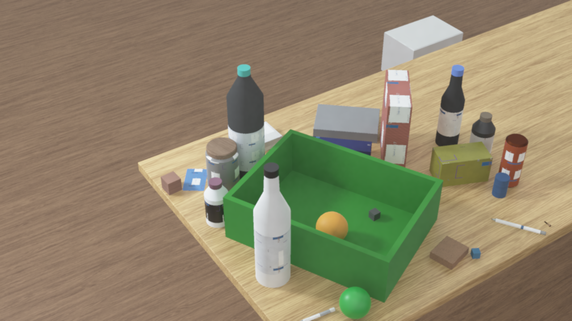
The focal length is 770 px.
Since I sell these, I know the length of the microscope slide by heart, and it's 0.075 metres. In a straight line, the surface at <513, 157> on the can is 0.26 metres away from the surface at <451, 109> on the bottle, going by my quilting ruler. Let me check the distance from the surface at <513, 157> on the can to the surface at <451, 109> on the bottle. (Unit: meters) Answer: 0.26
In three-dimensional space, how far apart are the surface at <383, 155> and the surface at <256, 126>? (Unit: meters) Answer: 0.42
